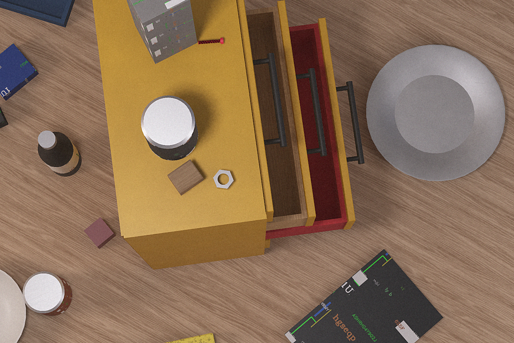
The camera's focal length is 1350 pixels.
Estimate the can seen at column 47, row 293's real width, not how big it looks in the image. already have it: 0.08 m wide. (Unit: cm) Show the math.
Real size = 8.0 cm (as stated)
No estimate is needed, so the answer is 8.0 cm.
